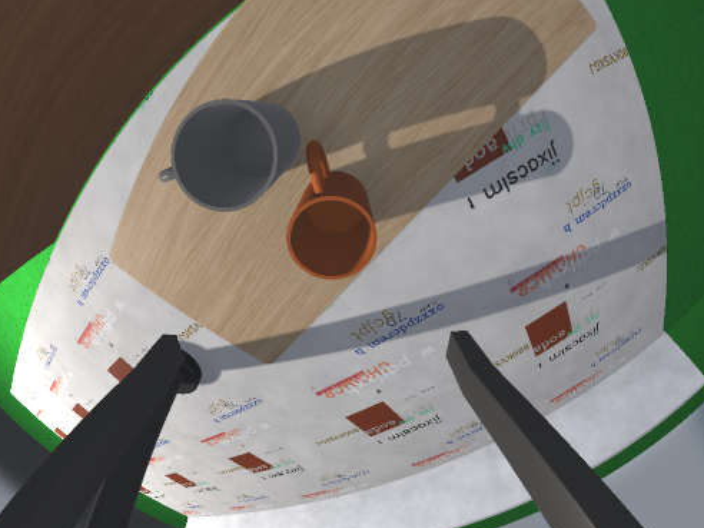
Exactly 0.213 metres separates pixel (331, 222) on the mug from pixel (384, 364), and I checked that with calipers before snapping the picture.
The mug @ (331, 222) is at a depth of 0.32 metres.
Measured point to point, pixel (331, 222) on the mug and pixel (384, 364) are 0.213 metres apart.
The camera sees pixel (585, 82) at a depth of 0.247 metres.
